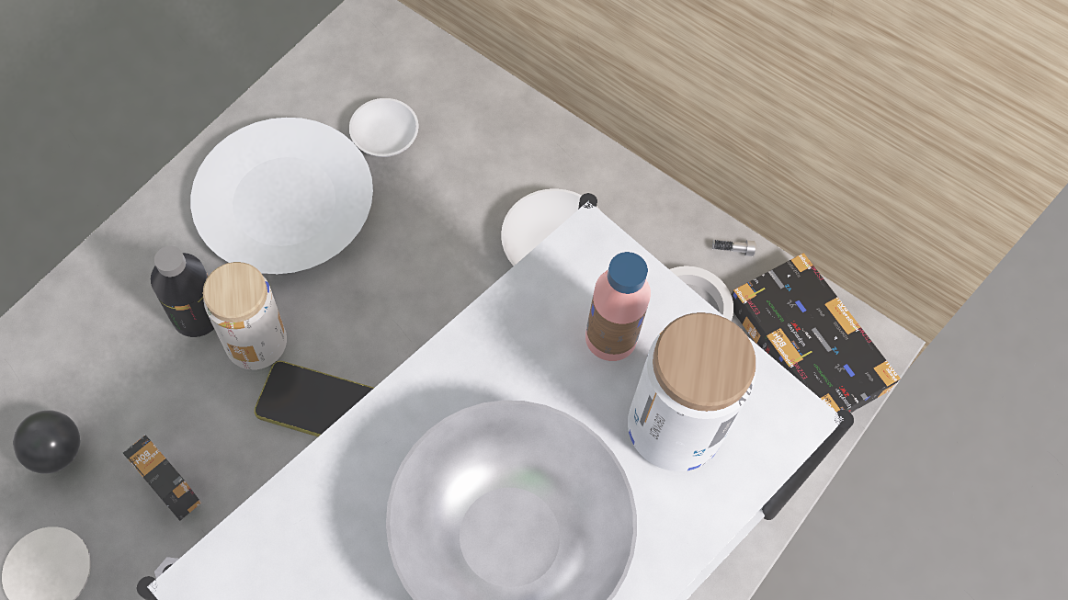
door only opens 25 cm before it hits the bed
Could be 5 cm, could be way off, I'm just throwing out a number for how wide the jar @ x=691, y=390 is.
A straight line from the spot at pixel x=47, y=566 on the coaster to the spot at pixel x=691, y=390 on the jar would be 74 cm long.
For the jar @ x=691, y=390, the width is 8 cm.
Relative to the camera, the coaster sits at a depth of 122 cm.
